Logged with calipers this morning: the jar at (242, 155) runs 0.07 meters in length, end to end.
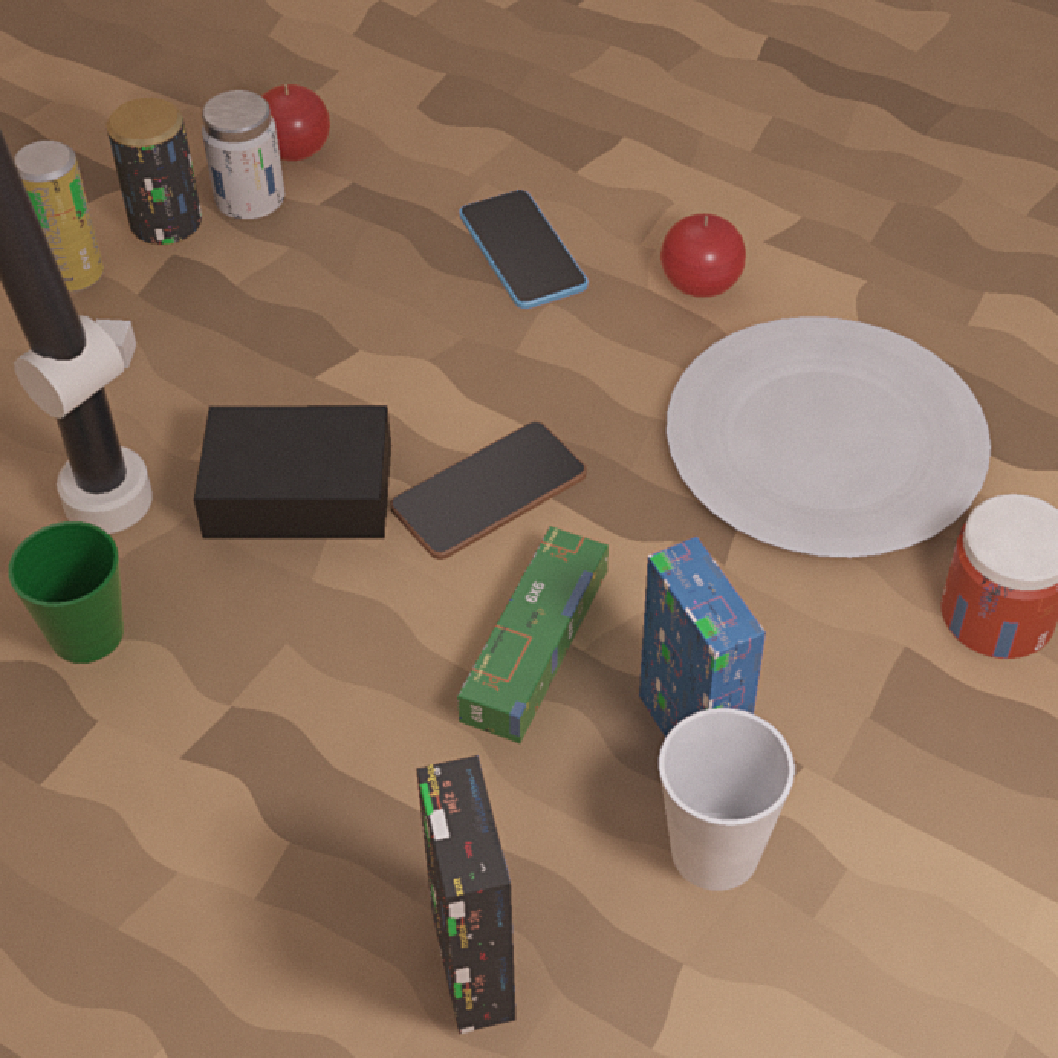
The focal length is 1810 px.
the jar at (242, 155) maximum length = 0.07 meters
